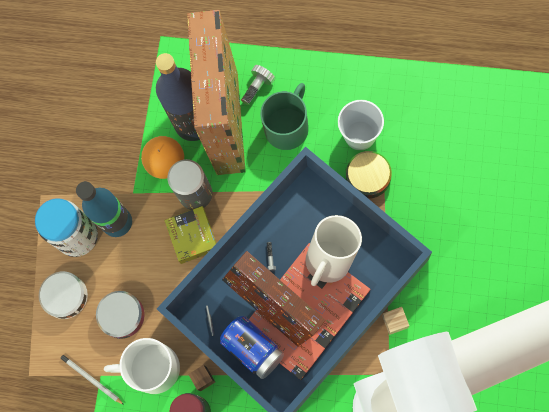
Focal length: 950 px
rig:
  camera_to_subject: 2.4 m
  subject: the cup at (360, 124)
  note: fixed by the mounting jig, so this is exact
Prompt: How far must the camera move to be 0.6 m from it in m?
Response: 1.8 m

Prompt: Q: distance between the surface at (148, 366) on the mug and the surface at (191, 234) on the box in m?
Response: 0.33 m

